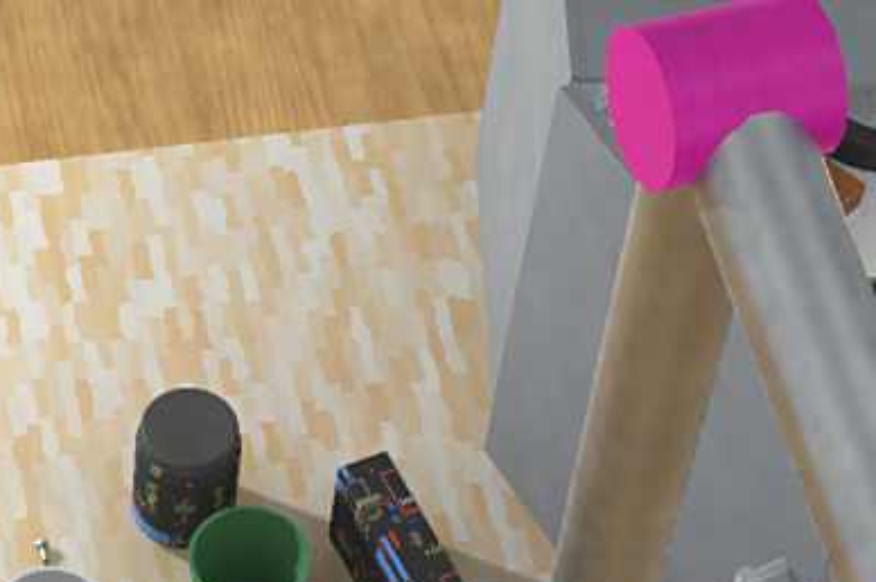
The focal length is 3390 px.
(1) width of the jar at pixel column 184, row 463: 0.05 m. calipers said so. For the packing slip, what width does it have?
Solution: 0.05 m
